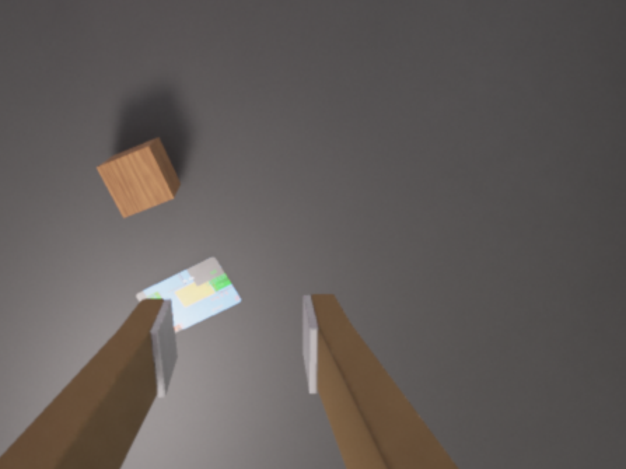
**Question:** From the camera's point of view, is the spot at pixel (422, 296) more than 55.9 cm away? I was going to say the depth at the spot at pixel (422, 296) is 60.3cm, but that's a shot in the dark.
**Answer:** nope

